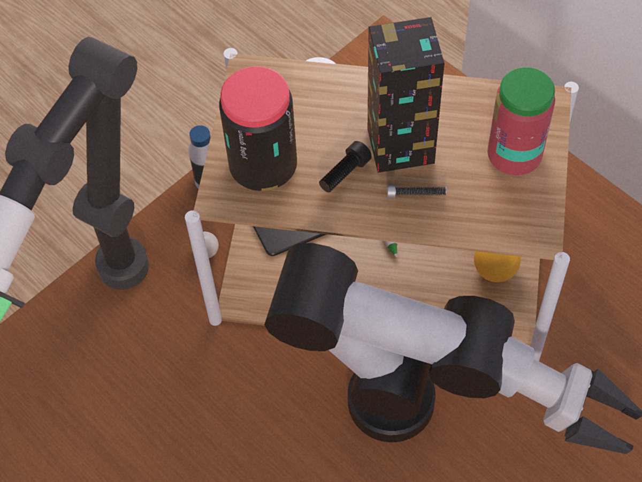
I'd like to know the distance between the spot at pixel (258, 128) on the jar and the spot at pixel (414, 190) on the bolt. 0.7 ft
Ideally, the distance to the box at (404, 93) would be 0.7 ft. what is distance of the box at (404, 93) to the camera 4.6 ft
